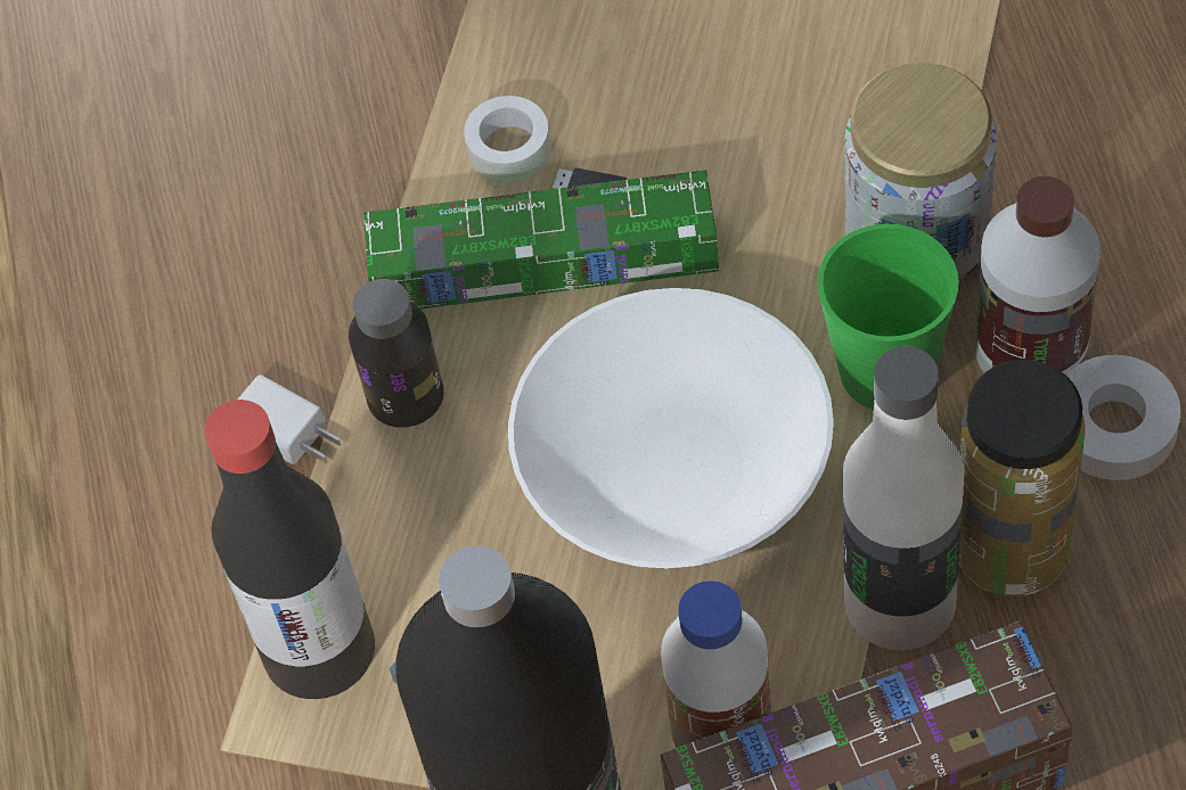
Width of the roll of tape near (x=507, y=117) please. 1.9 in
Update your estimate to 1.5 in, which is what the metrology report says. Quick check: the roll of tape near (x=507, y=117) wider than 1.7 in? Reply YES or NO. NO
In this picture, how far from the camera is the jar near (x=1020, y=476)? 43.1 in
